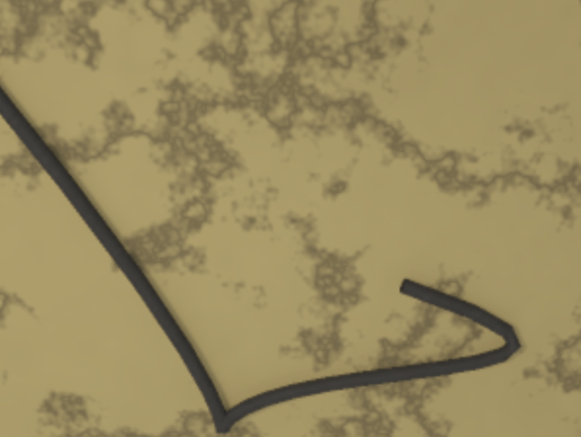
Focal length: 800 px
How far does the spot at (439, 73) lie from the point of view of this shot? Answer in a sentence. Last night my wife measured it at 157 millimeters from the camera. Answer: The depth is 157 millimeters.
